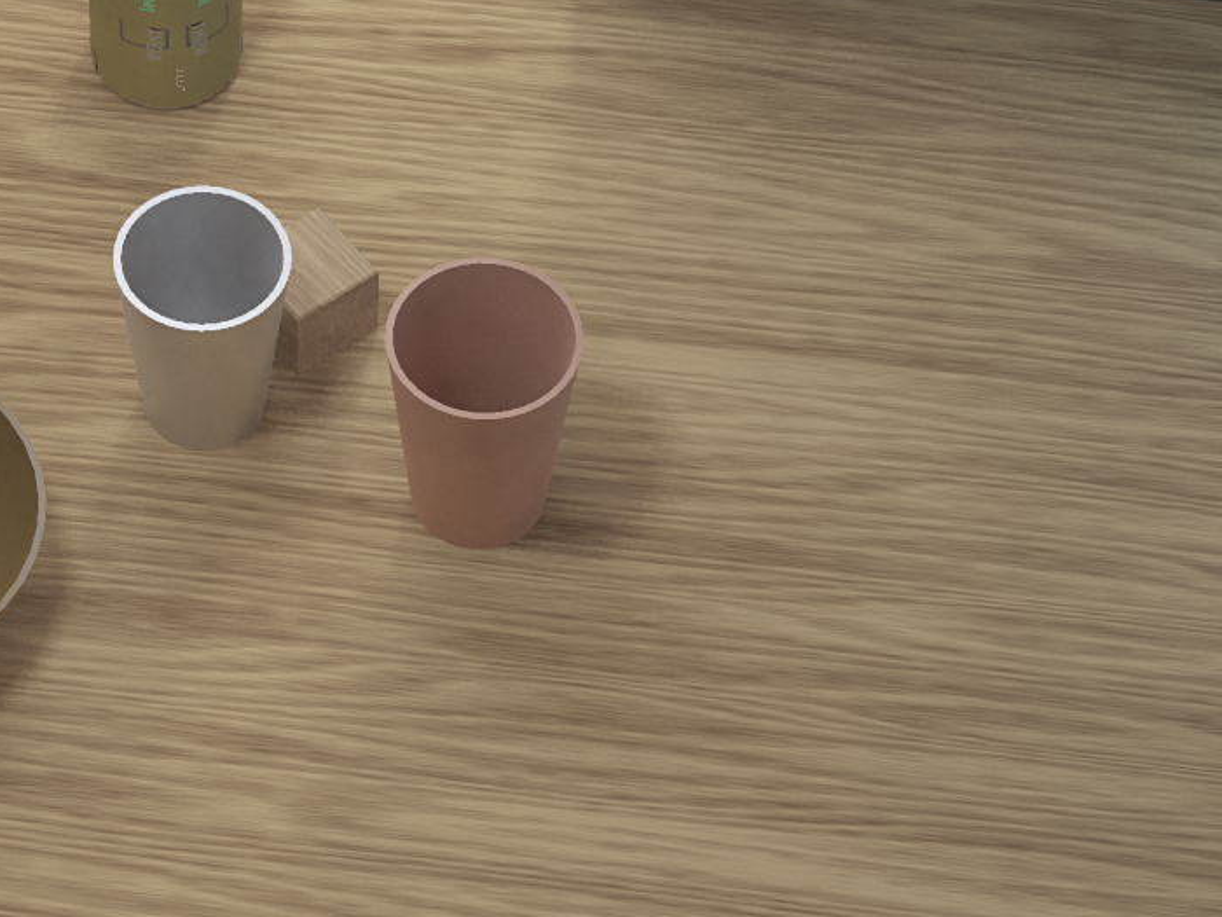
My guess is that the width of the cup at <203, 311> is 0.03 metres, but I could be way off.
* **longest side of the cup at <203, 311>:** 0.11 metres
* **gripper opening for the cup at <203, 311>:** 0.06 metres
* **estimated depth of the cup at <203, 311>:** 3.06 metres
